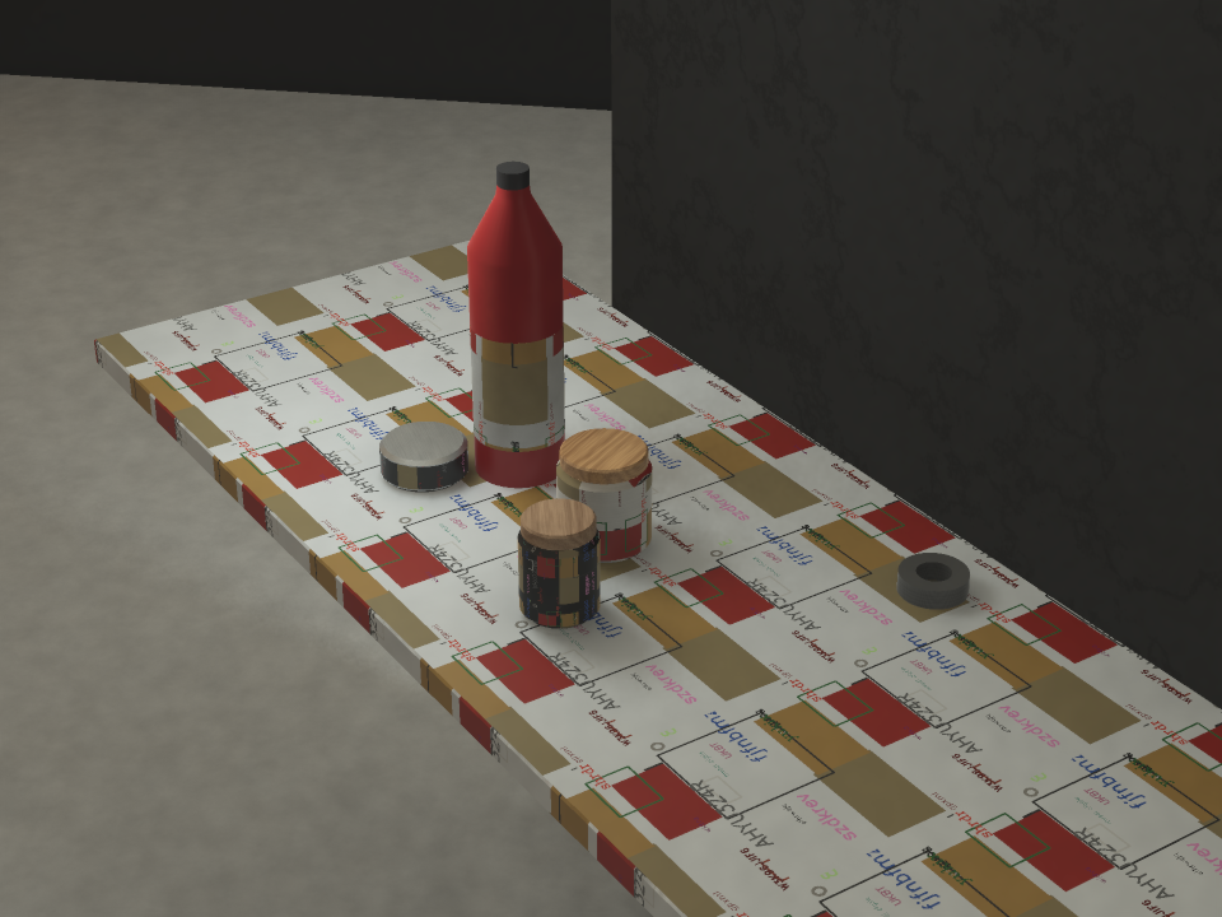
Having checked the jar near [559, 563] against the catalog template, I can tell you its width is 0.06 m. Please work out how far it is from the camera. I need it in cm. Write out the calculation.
Physical size ~ 6.0 cm (from the question)
Edges: (518, 563), (598, 563)
Size in the image = 598 - 518 = 80 px
Focal length ~ 2220 px
Depth = focal length * physical size / size in the image = 2220 * 6.0 / 80 = 166.5 cm
